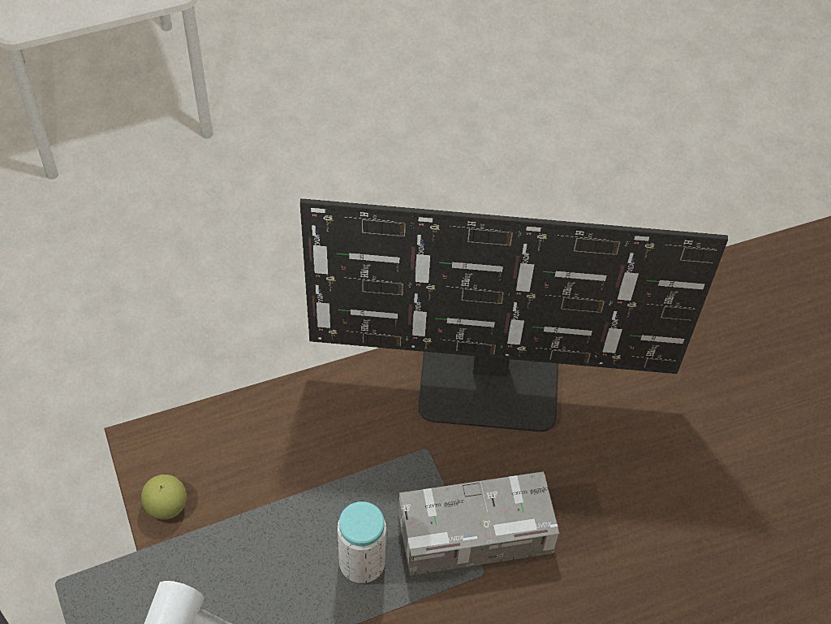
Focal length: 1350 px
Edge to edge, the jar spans 0.06 m.
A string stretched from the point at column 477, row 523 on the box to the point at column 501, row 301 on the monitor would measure 0.33 m.
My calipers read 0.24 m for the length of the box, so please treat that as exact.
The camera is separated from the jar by 1.99 m.
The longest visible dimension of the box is 0.24 m.
